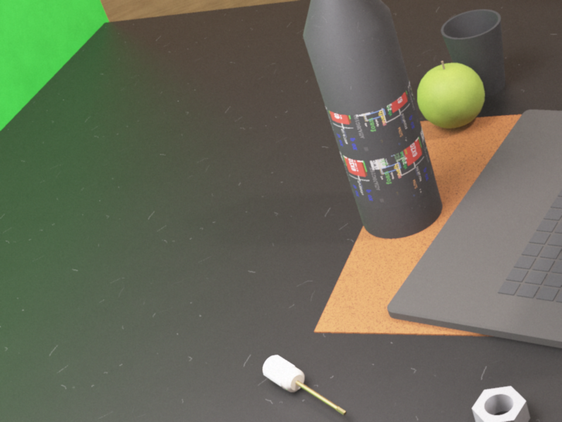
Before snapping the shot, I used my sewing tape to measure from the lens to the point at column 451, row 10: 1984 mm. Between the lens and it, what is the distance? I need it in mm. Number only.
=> 1984
